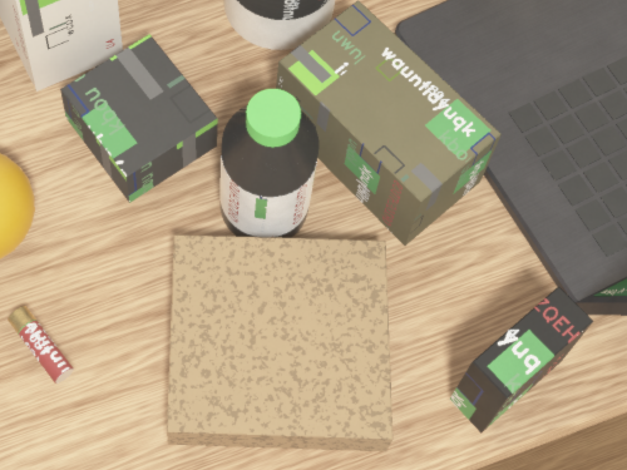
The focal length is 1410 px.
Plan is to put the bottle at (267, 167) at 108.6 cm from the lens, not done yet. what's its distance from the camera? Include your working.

Actual size ≈ 5.4 cm
Endpoints: (220, 161), (314, 164)
Apparent size = √((314 - 220)² + (164 - 161)²) = 94 px
Depth = focal length × actual size / apparent size = 1410 × 5.4 / 94 = 81.0 cm
